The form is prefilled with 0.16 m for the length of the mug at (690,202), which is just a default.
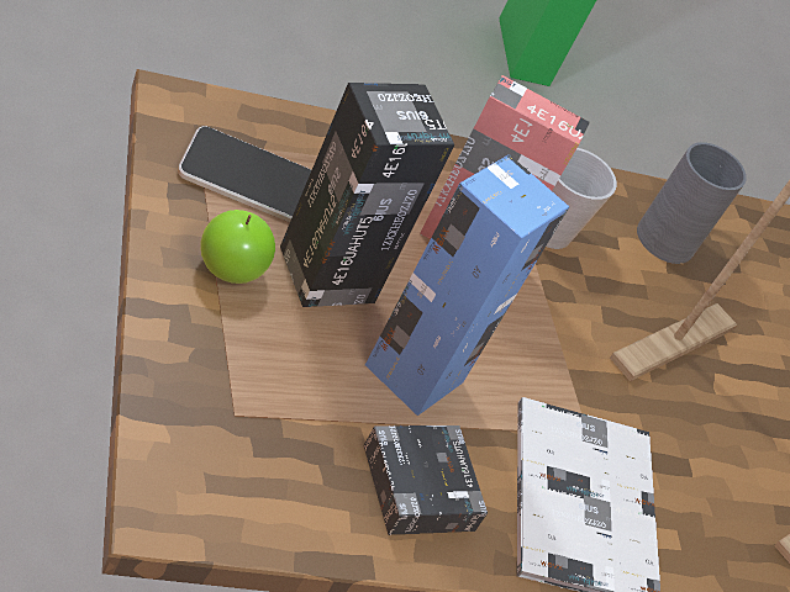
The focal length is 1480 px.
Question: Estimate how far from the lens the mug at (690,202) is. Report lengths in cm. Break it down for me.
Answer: Physical size ≈ 12.5 cm
Edge pixels: (656, 255), (726, 150)
Size in pixels = √((726 − 656)² + (255 − 150)²) = 126 px
Distance from the camera = focal length × physical size / size in pixels = 1480 × 12.5 / 126 = 146.8 cm
